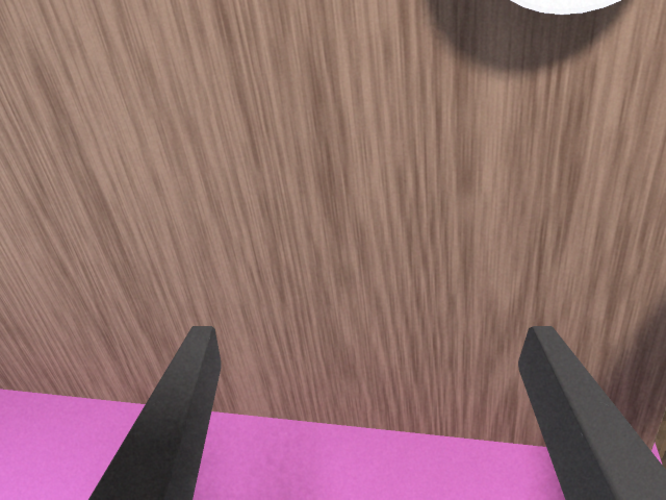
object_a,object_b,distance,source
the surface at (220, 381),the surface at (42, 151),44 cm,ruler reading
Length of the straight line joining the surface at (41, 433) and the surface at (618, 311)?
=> I get 95 cm.
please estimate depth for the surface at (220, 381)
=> Depth: 85.9 cm.
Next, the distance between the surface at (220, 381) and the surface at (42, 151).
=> I'll go with the given 44 cm.
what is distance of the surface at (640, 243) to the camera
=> It's 56 cm away.
